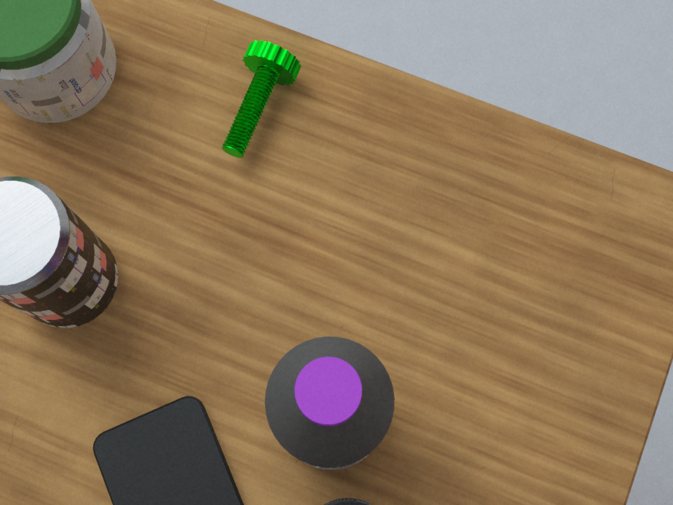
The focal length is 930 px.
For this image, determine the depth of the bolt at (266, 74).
24.5 inches
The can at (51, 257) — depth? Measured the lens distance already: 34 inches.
34 inches
